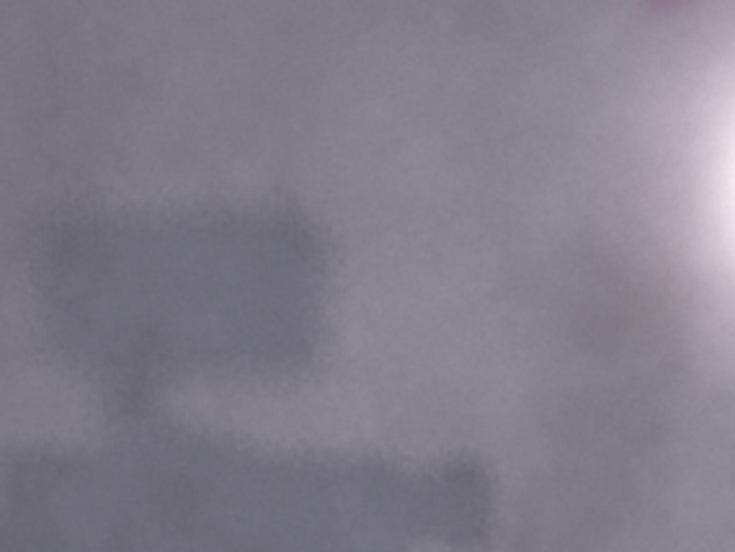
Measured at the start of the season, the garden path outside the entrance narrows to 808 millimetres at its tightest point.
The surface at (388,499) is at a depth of 379 millimetres.
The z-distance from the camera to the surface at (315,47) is 374 millimetres.
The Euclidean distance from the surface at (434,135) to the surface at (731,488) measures 191 millimetres.
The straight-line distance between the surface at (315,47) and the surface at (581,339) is 160 millimetres.
